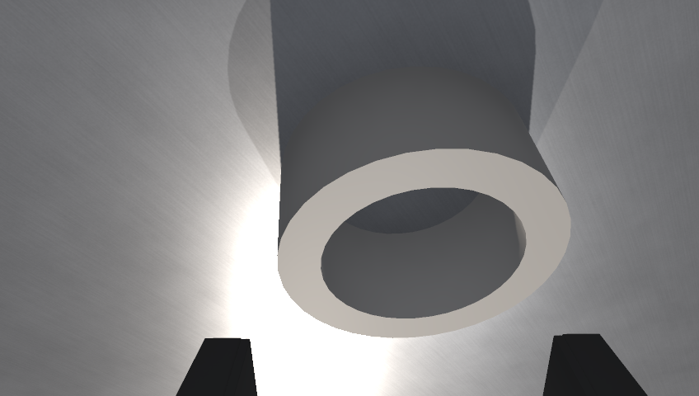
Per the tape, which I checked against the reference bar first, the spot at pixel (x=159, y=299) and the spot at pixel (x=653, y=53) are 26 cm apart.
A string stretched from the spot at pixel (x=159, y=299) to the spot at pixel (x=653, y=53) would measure 26 cm.
